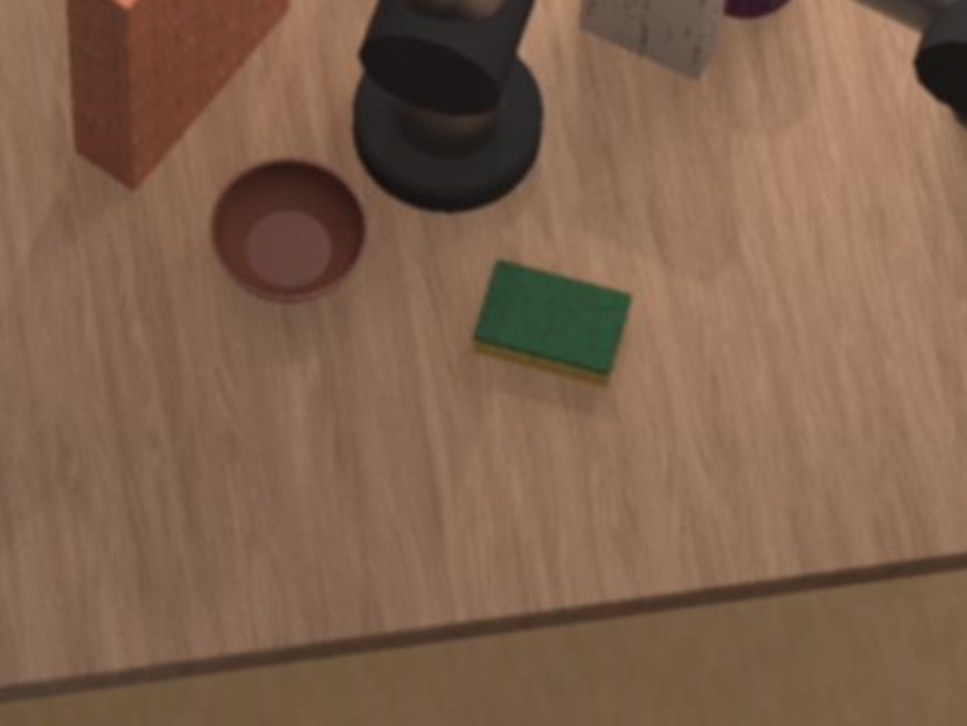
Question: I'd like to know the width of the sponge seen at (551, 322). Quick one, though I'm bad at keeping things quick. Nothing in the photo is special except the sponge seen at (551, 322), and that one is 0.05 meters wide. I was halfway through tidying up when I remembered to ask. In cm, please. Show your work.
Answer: Physical span ≈ 5.0 cm (given)
No estimate is needed, so the answer is 5.0 cm.
